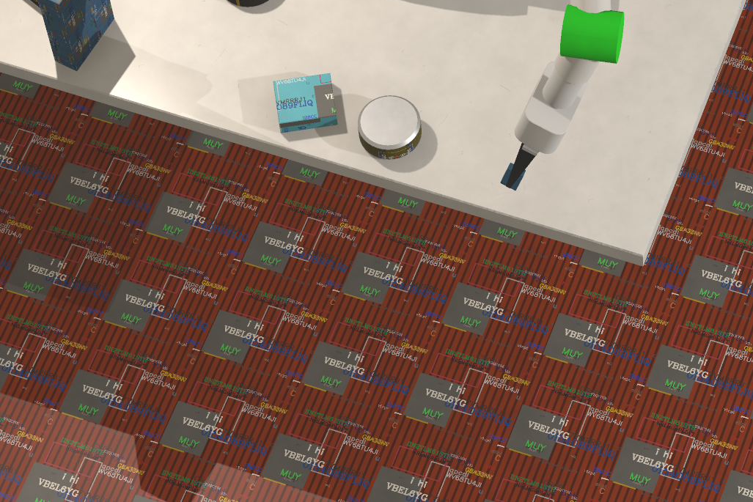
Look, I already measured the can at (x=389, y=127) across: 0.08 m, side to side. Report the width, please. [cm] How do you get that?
True span = 8.0 cm (from the question)
So the width is 8.0 cm.
